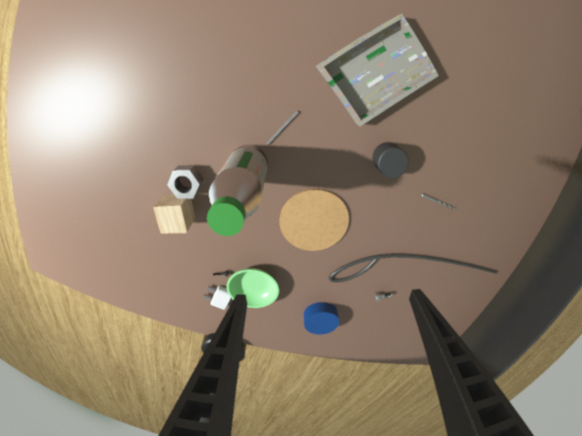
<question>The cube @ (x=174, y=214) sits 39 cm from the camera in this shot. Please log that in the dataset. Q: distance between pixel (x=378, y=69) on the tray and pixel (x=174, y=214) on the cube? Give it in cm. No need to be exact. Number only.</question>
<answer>35</answer>
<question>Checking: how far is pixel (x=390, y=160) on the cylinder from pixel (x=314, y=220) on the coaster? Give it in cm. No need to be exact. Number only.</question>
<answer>15</answer>
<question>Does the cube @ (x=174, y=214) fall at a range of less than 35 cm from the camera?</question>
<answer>nope</answer>
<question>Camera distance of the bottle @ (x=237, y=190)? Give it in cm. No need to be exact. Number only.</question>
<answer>27</answer>
